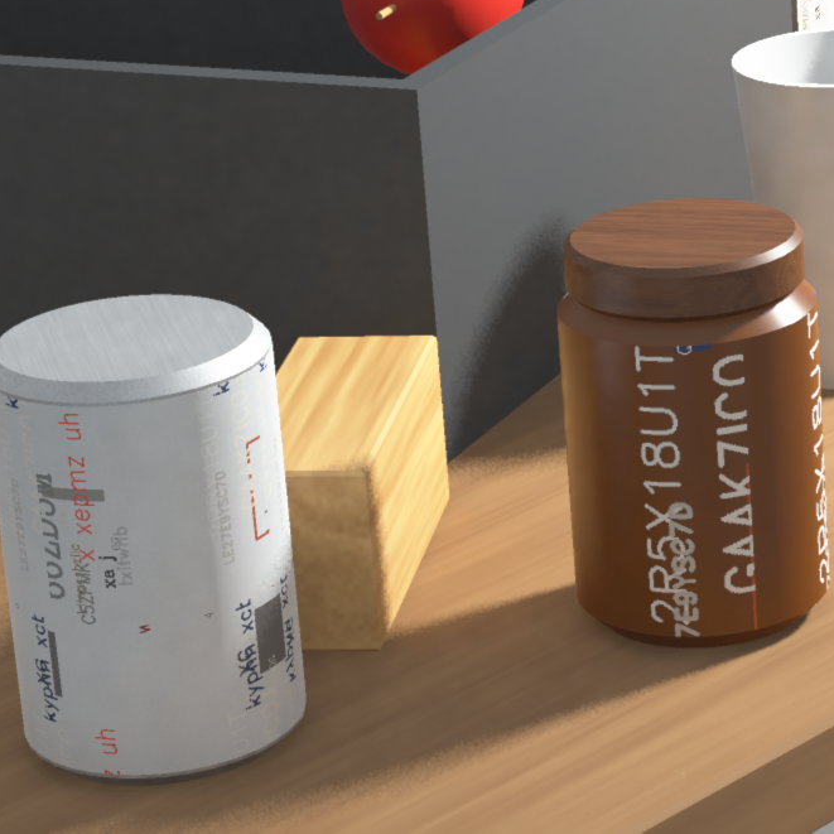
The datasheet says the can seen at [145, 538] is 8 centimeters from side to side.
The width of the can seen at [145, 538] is 8 centimeters.
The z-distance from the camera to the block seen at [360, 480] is 113 centimeters.
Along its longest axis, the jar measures 14 centimeters.
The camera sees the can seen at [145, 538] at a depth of 104 centimeters.
